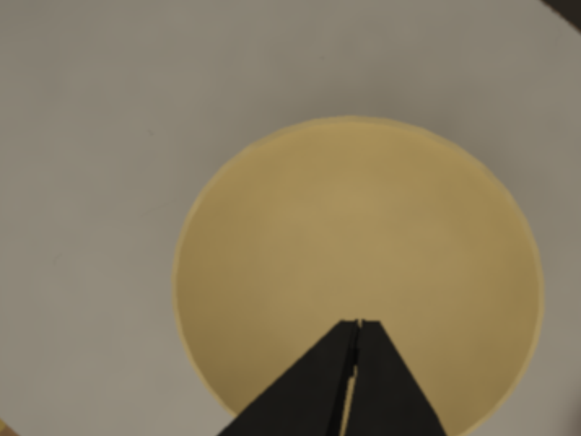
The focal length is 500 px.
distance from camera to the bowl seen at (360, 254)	11.5 inches.
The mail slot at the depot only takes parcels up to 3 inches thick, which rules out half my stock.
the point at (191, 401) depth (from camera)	13.5 inches.
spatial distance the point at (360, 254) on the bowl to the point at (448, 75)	4.6 inches.
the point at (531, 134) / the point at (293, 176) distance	5.5 inches.
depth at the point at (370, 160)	10.4 inches.
